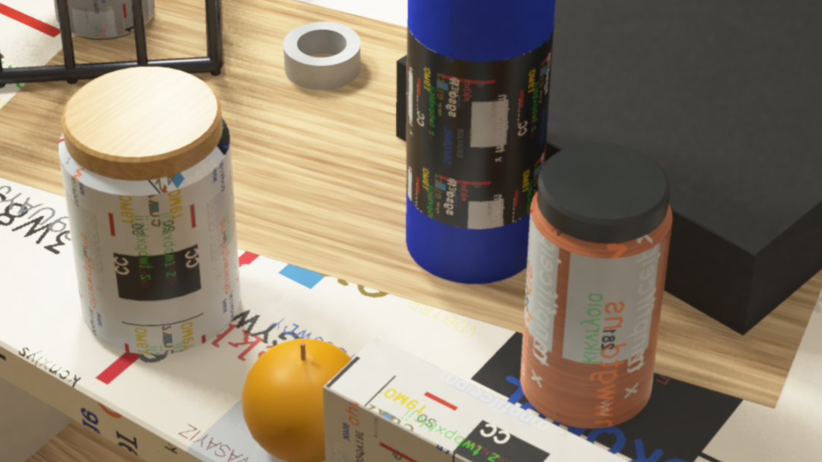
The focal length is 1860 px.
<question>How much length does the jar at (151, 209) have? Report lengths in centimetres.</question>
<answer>15.1 cm</answer>
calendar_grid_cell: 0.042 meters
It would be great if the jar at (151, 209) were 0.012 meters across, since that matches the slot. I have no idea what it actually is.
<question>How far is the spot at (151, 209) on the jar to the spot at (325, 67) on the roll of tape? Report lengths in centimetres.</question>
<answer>27.1 cm</answer>
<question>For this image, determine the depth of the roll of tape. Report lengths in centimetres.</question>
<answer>116 cm</answer>
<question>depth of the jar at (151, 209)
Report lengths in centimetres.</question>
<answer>91.6 cm</answer>
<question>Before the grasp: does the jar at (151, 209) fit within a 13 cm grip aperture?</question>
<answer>yes</answer>
